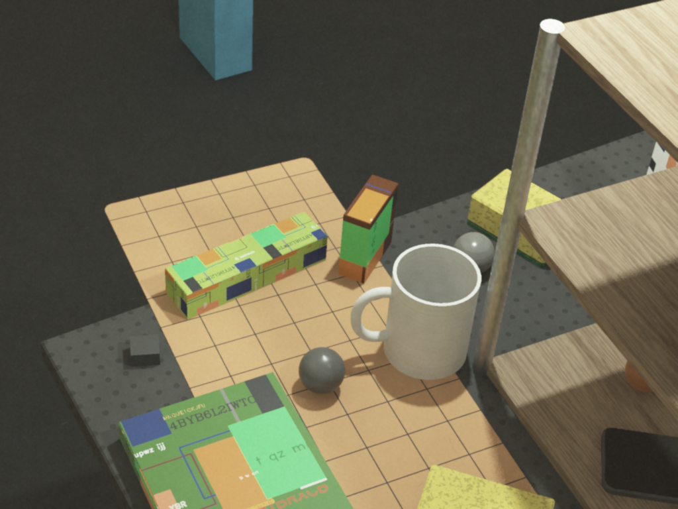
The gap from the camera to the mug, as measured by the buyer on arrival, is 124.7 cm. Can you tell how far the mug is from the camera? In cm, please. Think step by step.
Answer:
Depth ≈ 124.7 cm (from the question)
So the depth is 124.7 cm.
